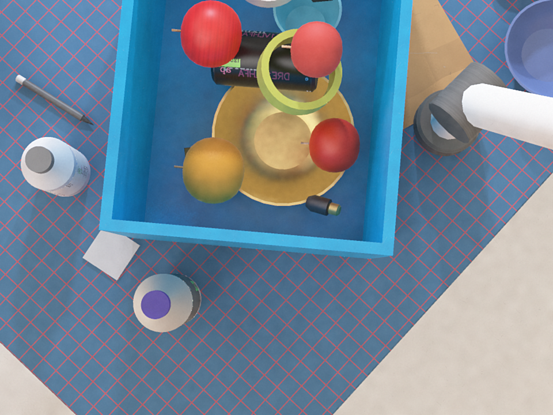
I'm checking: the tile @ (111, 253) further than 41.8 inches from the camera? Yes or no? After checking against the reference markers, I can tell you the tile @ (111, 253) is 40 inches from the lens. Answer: no
